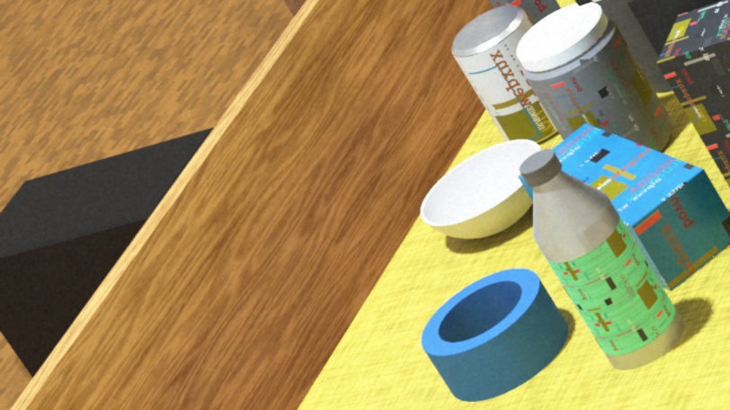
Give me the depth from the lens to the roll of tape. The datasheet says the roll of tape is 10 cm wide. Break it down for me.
True size ~ 10.0 cm (from the question)
Edge pixels: (438, 370), (551, 299)
Size in the image = sqrt((551 - 438)**2 + (370 - 299)**2) = 133 px
Focal length ~ 3540 px
Distance from the camera = focal length * true size / size in the image = 3540 * 10.0 / 133 = 266.2 cm
